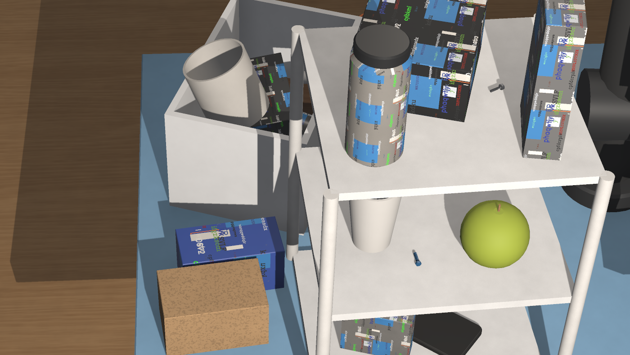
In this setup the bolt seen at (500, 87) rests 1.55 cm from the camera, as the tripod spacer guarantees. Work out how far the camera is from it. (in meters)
Roughly 1.55 m. The 1.55 cm figure must have the wrong number or unit.
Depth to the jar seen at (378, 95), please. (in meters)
Around 1.38 m.
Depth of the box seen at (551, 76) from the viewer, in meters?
I'd estimate 1.4 m.
